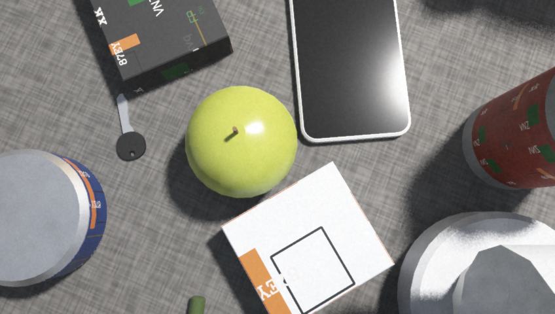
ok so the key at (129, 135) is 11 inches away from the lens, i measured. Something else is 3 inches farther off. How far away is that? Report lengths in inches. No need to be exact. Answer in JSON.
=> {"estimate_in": 14}
